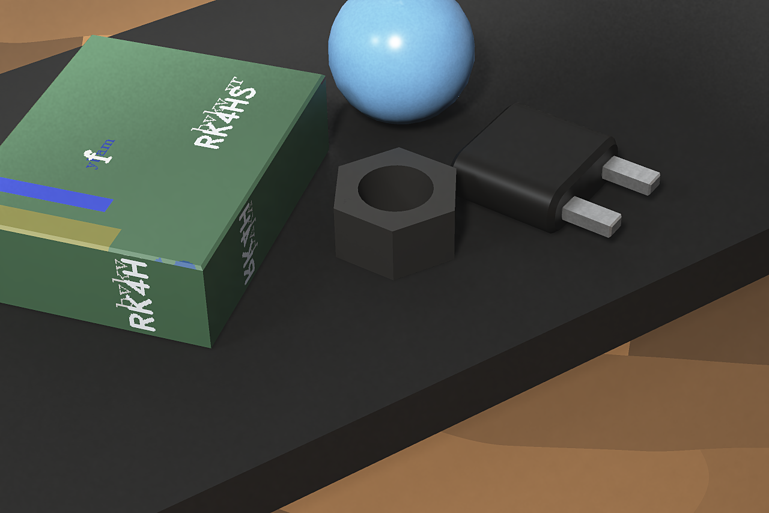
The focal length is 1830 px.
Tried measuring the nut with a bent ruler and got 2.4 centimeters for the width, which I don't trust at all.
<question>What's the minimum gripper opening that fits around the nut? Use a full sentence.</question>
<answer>Measured across, the nut comes to 3.2 centimeters.</answer>
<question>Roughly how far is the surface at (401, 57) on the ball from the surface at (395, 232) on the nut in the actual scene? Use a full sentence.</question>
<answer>The distance from the surface at (401, 57) on the ball to the surface at (395, 232) on the nut is 6.1 centimeters.</answer>
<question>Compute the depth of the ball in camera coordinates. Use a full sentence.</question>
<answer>The camera is separated from the ball by 51.4 centimeters.</answer>
